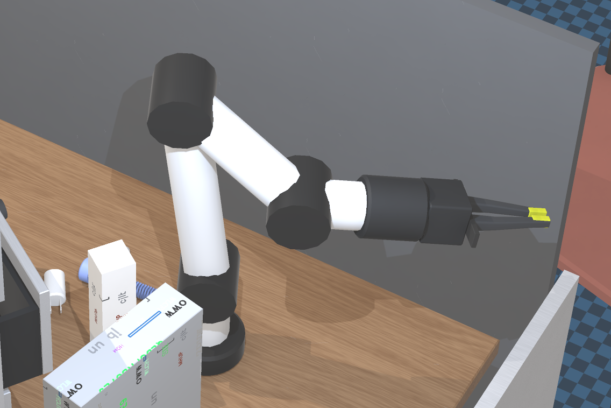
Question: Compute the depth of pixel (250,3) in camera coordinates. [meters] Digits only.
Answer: 2.93

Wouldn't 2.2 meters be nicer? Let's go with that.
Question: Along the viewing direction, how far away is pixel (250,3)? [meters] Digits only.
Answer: 2.93

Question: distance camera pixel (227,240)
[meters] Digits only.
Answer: 2.77

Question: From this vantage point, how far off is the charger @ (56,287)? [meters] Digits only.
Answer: 2.88

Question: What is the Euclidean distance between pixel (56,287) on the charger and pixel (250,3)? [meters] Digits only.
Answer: 0.43

